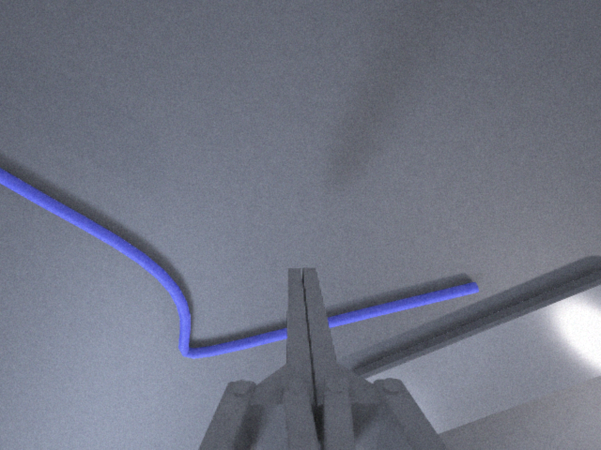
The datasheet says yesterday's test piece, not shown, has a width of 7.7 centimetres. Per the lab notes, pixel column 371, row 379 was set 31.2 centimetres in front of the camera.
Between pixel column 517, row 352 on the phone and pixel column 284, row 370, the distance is 23.2 centimetres.
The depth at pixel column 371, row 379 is 31.2 centimetres.
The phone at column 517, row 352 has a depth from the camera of 31.3 centimetres.
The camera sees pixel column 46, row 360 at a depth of 28.5 centimetres.
